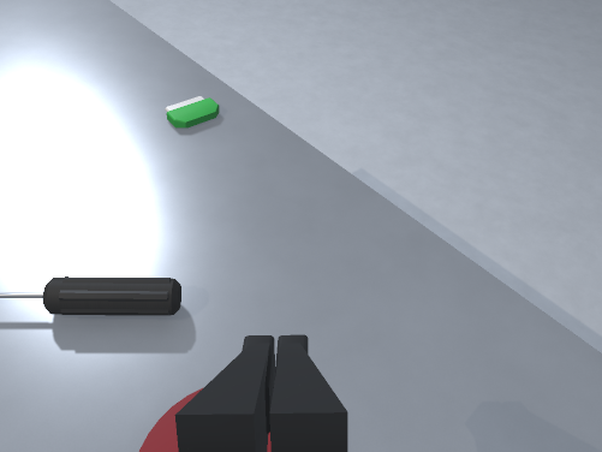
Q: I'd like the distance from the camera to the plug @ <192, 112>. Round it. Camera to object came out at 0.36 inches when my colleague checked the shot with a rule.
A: 0.36 inches can't be right. It looks like about 18 inches.
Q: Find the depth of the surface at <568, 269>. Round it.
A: 56 inches.
